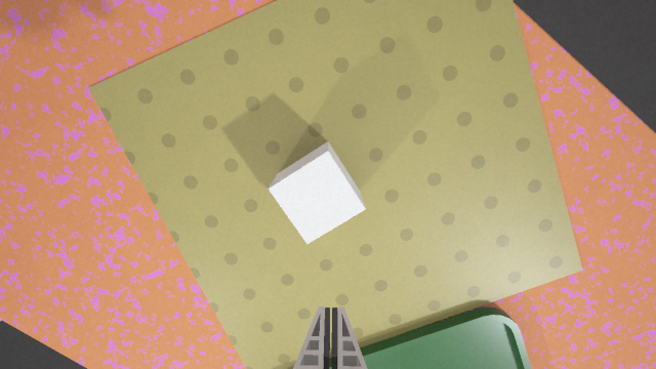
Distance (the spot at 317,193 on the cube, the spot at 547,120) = 204 mm
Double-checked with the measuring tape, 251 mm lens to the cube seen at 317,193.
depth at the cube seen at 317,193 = 251 mm
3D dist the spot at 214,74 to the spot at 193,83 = 19 mm
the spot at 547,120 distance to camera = 290 mm
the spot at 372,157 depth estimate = 296 mm
